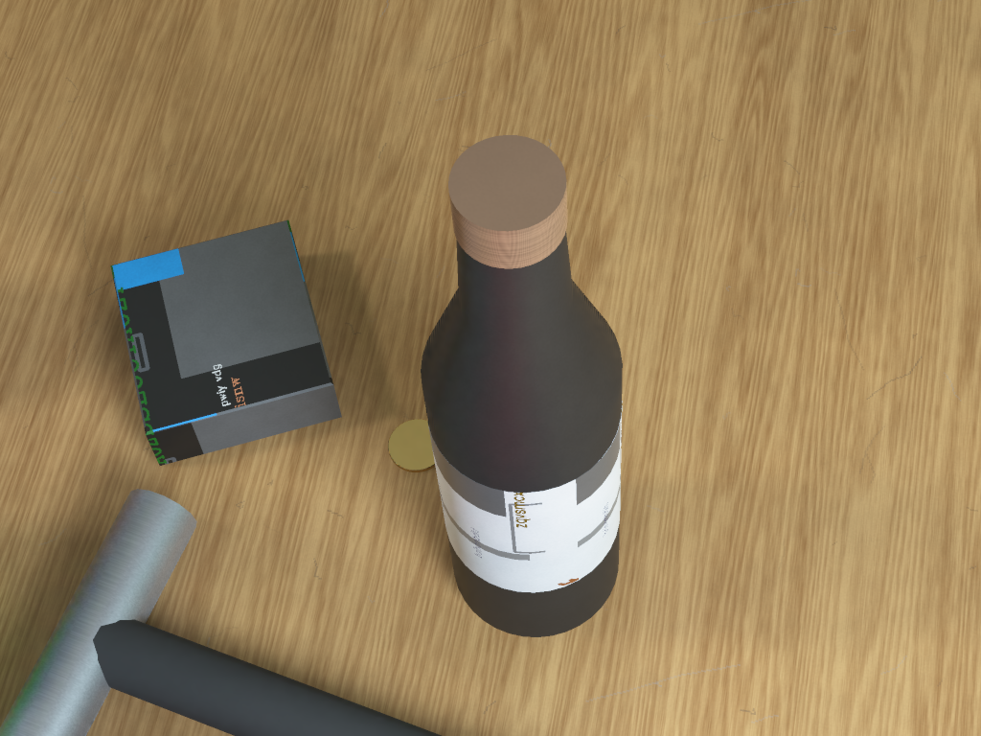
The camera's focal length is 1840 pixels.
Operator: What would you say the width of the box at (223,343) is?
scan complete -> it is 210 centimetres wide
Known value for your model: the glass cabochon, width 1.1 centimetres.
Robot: It looks closer to 7 centimetres, so I'd double-check that 210 centimetres.
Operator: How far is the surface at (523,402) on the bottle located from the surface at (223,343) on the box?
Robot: 20.3 centimetres
